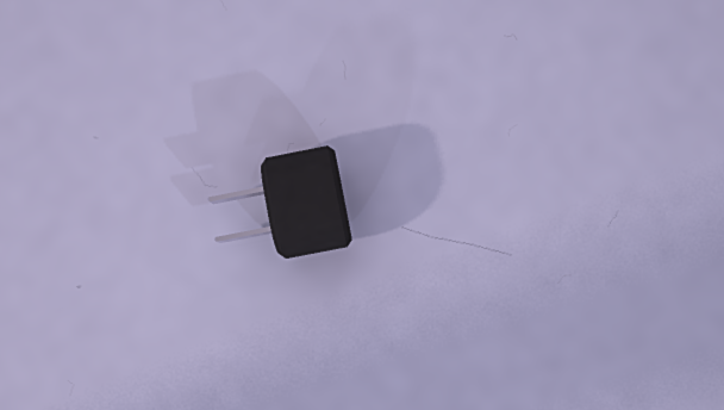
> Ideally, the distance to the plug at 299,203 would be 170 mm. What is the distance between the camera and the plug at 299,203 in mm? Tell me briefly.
The plug at 299,203 is at a depth of 236 millimetres.
